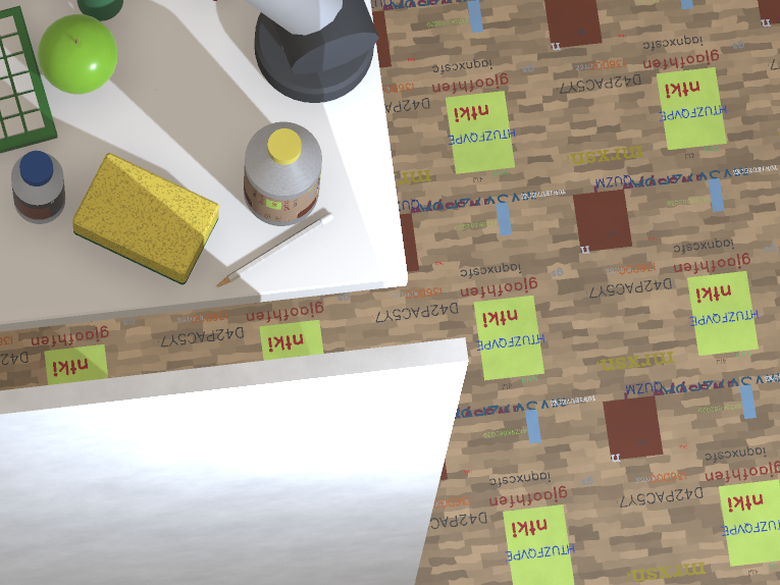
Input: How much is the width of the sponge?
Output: 0.08 m.
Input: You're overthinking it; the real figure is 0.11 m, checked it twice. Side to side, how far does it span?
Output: 0.11 m.
